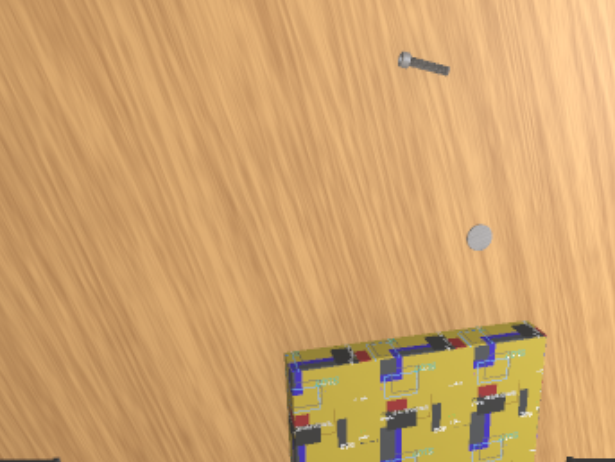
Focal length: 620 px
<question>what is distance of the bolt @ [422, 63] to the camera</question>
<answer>37.7 cm</answer>
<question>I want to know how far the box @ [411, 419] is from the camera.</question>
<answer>41.8 cm</answer>
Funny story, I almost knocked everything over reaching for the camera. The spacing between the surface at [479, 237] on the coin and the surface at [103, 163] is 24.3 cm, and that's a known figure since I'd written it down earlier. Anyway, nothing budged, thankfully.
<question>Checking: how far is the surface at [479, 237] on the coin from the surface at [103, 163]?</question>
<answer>24.3 cm</answer>
